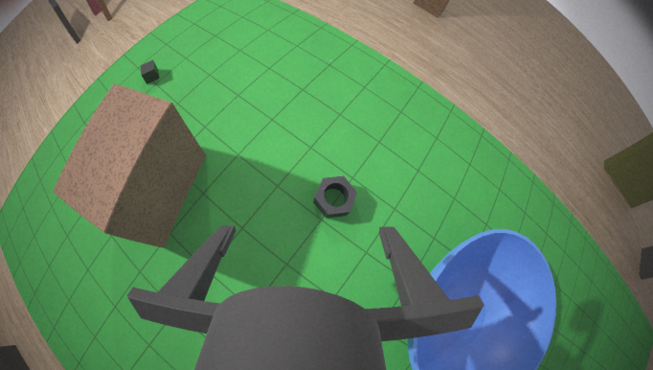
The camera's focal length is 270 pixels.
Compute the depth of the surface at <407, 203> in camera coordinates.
251 millimeters
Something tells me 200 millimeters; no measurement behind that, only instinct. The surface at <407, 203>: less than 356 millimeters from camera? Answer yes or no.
yes
